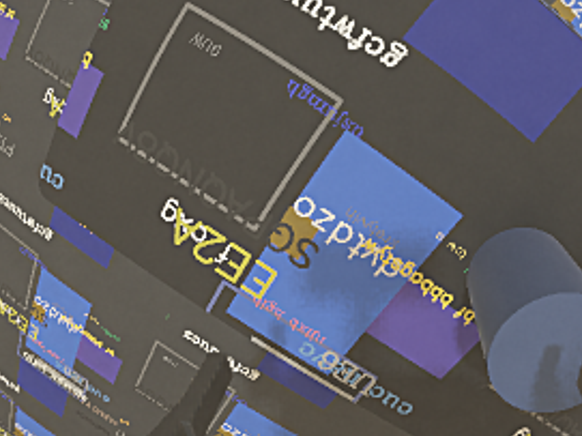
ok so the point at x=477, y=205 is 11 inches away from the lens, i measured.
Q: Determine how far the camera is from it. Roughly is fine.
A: 11 inches.
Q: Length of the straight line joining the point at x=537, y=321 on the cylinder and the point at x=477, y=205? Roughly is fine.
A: Approximately 4 inches.
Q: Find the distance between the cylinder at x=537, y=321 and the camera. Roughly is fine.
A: Approximately 8 inches.
